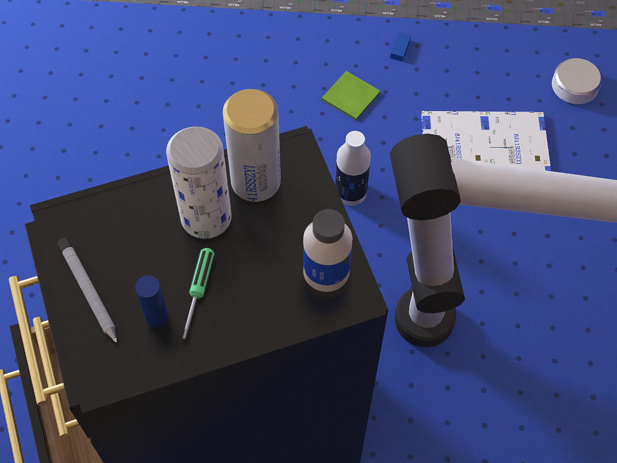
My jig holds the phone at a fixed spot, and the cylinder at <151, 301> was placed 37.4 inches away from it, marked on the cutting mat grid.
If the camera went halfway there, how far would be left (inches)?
18.7 inches

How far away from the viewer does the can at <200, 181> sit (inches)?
37.4 inches

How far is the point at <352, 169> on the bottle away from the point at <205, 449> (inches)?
23.9 inches

